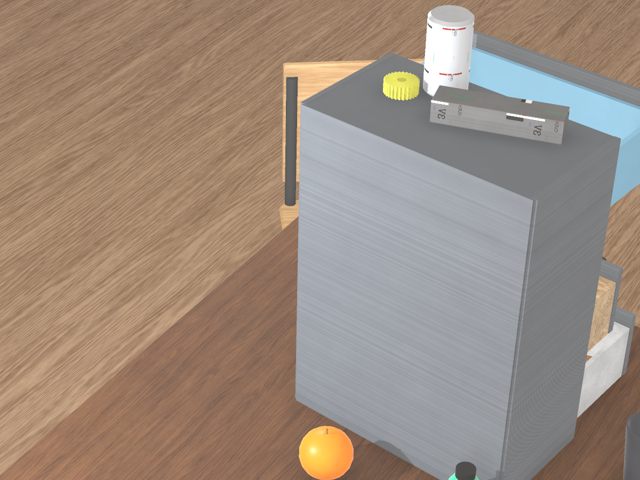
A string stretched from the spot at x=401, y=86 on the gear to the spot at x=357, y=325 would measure 0.37 m.
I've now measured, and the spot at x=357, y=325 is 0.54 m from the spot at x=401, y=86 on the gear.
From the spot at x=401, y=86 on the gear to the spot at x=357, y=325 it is 0.54 m.
